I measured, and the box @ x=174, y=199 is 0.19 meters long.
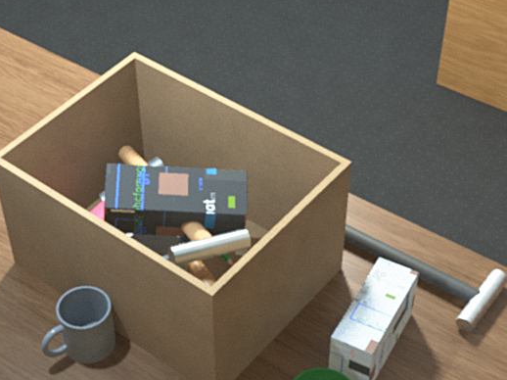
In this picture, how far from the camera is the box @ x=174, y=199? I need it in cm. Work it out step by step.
Physical span = 19.0 cm (from the question)
Opposite edges: (105, 197), (247, 205)
Span in pixels = √((247 - 105)² + (205 - 197)²) = 142 px
Focal length ≈ 1090 px
Distance from the camera = focal length · physical span / span in pixels = 1090 · 19.0 / 142 = 145.8 cm
